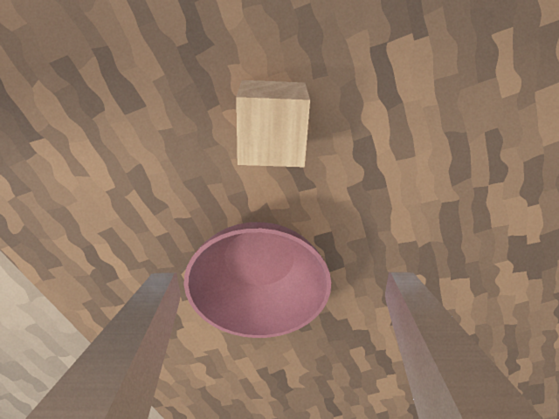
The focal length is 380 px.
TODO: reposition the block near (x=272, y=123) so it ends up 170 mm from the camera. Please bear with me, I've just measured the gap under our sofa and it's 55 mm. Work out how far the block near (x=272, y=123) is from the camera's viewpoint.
199 mm.
